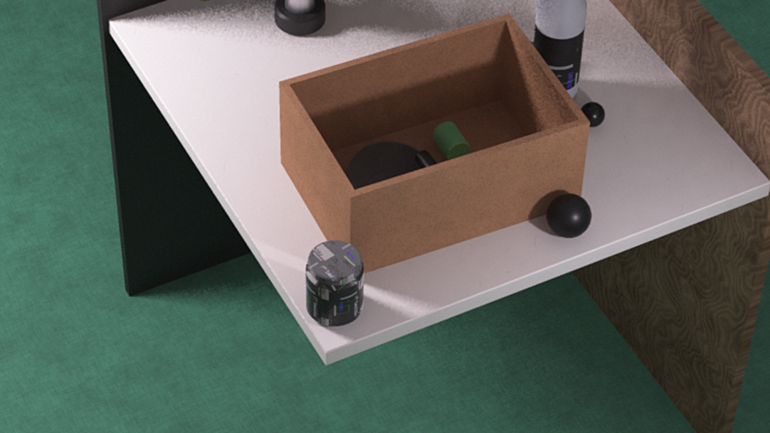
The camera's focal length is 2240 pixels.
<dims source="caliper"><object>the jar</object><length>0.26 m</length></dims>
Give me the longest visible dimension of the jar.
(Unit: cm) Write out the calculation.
Actual size = 26.0 cm (given)
No estimate is needed, so the answer is 26.0 cm.
